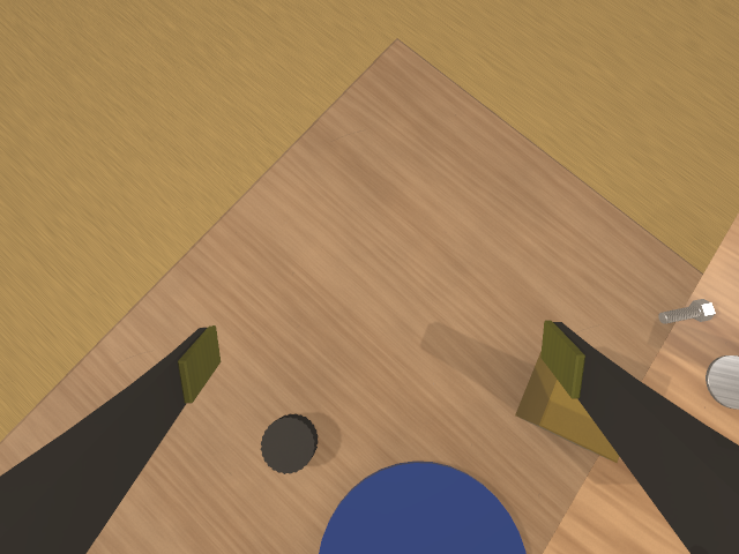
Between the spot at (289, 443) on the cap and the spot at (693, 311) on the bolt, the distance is 8 inches.
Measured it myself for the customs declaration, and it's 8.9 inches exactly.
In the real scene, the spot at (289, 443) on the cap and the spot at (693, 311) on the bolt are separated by 8.9 inches, point to point.
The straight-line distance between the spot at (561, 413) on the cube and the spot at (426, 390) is 2.7 inches.
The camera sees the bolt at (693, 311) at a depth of 9.4 inches.
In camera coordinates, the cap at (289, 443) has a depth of 8.8 inches.
